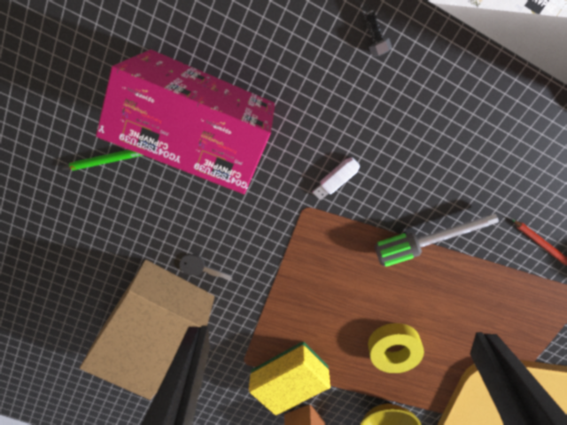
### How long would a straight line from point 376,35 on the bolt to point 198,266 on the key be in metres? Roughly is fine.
0.3m

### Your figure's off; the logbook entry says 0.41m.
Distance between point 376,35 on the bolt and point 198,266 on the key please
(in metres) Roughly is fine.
0.41m

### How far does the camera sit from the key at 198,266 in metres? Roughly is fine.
0.67m

